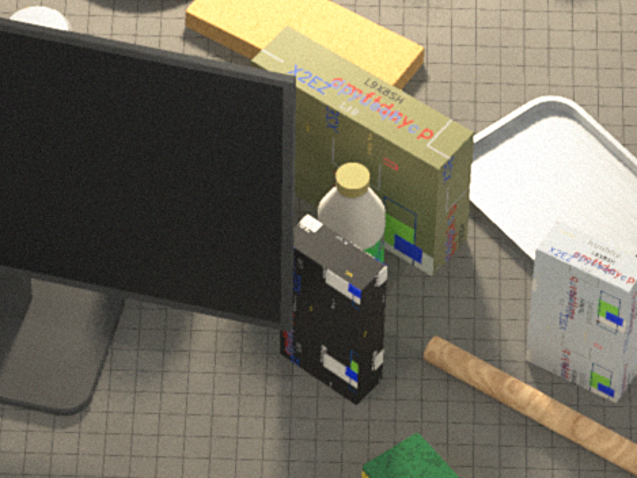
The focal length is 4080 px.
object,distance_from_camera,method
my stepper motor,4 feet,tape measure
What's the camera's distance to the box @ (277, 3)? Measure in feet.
13 feet
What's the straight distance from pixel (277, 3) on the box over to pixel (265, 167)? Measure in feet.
1.7 feet
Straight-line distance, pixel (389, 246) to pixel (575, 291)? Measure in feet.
0.8 feet
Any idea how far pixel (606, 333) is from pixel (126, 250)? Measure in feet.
1.4 feet
